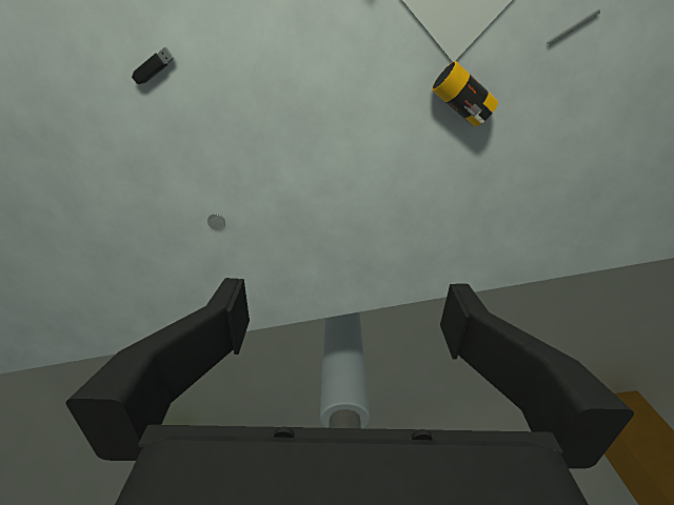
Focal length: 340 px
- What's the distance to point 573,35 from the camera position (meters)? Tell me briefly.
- Point 573,35 sits about 0.341 m away.
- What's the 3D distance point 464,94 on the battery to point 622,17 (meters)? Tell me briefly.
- About 0.171 m apart.
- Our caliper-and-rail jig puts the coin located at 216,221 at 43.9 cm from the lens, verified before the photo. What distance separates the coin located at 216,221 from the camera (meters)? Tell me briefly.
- From what you told me, 0.439 m.
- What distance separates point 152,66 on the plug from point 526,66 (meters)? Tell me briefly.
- I get 0.385 m.
